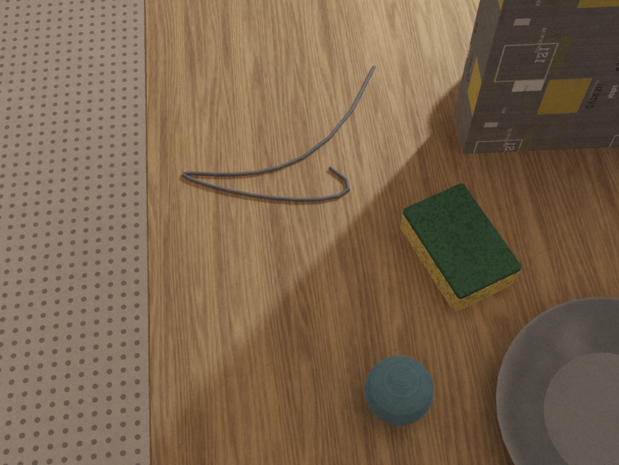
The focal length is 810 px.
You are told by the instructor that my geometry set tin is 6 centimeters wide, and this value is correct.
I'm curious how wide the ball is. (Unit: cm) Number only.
5.5
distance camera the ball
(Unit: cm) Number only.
63.7
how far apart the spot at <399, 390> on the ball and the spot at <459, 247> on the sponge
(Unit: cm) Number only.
15.4
